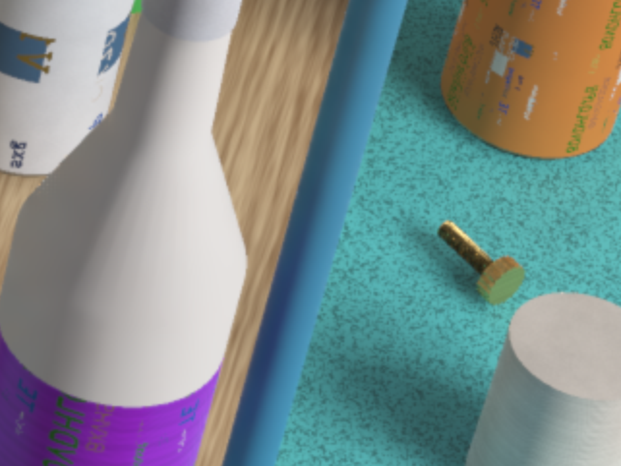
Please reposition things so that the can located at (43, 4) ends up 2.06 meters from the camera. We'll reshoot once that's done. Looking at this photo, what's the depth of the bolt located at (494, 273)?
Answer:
It's roughly 1.71 meters from the lens.
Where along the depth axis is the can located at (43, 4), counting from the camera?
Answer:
1.65 meters.
